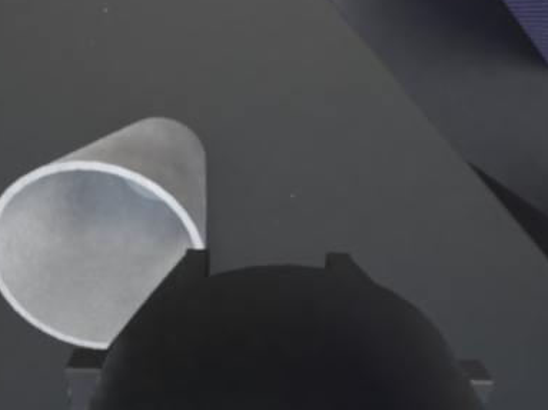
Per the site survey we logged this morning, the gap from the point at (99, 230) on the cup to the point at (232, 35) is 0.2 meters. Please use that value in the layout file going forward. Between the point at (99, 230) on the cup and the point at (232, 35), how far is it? Using the given value, 0.2 meters.
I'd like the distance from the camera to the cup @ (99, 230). Depth: 0.31 meters.
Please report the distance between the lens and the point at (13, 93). That's 0.321 meters.
